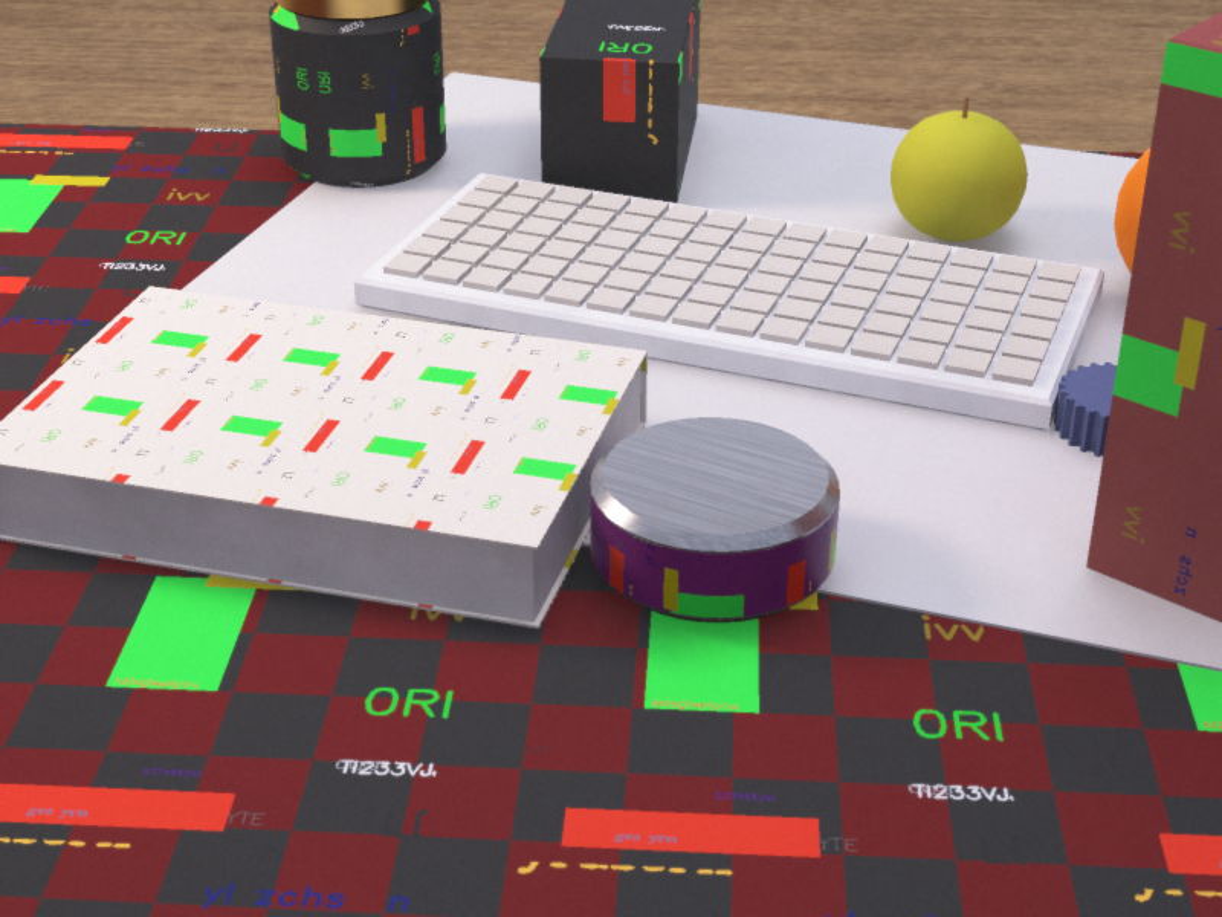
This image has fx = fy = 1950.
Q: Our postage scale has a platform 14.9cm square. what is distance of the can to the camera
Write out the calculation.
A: Physical size ≈ 8.3 cm
Endpoints: (590, 520), (837, 520)
Size in pixels = 837 − 590 = 247 px
Distance = focal length × physical size / size in pixels = 1950 × 8.3 / 247 = 65.5 cm
